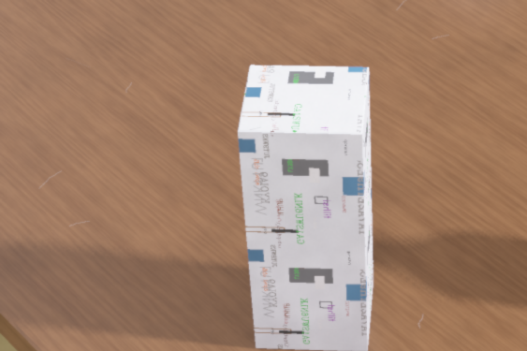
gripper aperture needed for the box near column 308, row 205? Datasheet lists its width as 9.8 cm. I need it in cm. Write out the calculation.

Actual size = 9.8 cm, as given
There's nothing to calculate: the width is 9.8 cm.
